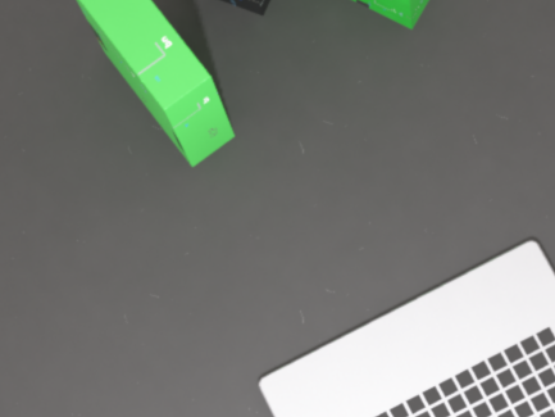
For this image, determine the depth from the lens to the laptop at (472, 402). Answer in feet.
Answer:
6.2
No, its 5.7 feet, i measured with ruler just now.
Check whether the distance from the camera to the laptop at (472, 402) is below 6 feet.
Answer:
Yes
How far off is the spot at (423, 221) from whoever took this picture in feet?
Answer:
5.9
